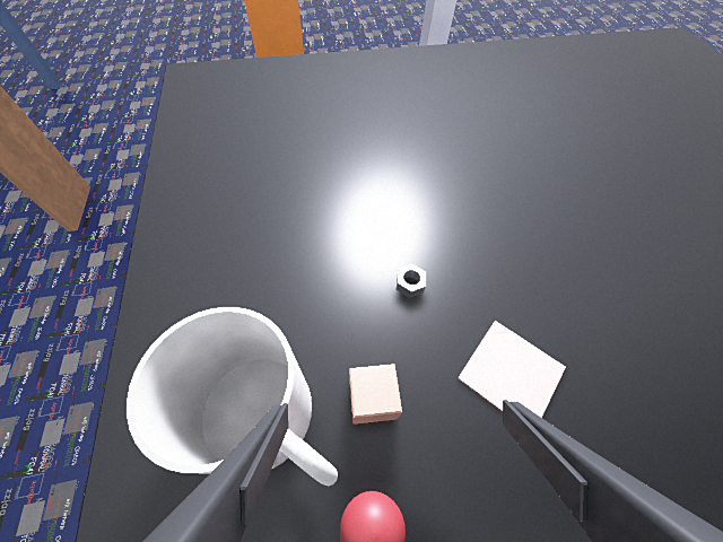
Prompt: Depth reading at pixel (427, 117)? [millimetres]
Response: 459

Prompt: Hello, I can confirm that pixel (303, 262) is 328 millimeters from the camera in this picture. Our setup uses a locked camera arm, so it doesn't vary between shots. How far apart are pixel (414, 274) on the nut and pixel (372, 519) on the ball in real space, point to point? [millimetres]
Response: 193

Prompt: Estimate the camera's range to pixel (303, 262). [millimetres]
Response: 328

